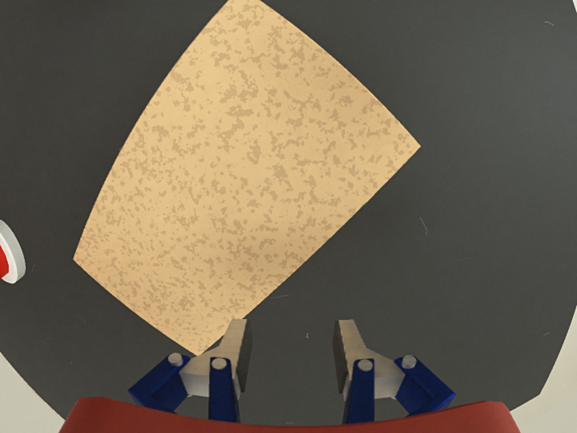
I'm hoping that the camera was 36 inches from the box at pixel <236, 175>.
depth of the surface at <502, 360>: 11.2 inches
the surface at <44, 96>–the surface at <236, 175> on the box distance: 9.1 inches
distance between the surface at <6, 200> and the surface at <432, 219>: 18.3 inches
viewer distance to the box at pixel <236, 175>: 5.5 inches
